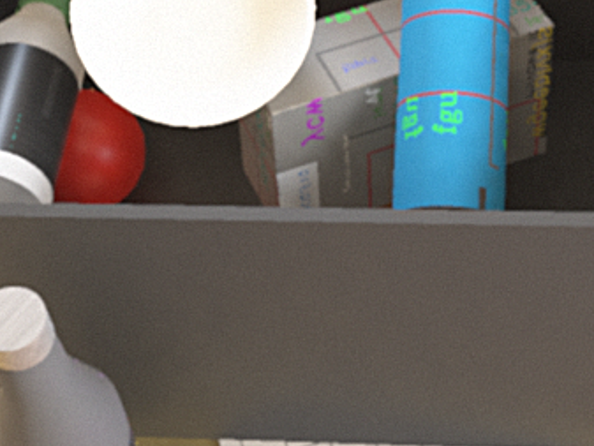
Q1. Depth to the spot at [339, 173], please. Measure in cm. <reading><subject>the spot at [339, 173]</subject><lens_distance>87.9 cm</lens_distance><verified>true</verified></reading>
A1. Along the camera's viewing axis, the spot at [339, 173] is 87.9 cm out.

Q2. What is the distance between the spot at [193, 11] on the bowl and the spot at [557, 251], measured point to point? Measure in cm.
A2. The distance from the spot at [193, 11] on the bowl to the spot at [557, 251] is 24 cm.

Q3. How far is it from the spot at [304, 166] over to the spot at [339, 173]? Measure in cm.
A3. The segment joining the spot at [304, 166] and the spot at [339, 173] has a length of 2.3 cm.

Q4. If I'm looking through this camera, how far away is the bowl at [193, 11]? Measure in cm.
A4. The camera is separated from the bowl at [193, 11] by 86.1 cm.

